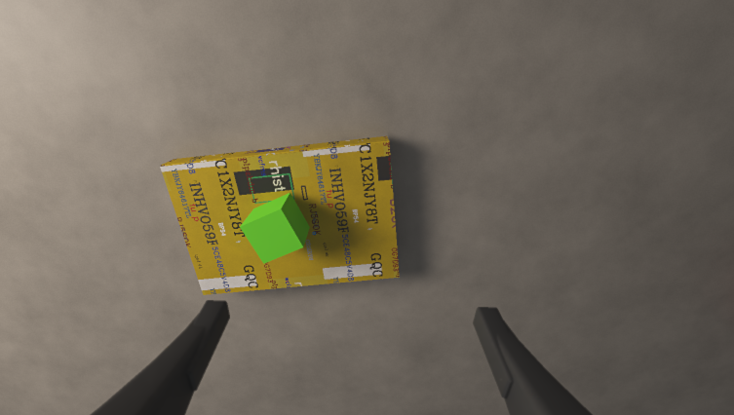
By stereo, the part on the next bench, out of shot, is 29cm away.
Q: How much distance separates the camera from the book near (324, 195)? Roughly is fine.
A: The distance between the lens and the book near (324, 195) is 26cm.
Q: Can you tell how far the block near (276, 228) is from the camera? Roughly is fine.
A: The range from the camera to the block near (276, 228) is 23cm.
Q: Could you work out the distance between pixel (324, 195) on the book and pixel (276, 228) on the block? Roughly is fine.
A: The straight-line distance between pixel (324, 195) on the book and pixel (276, 228) on the block is 5cm.
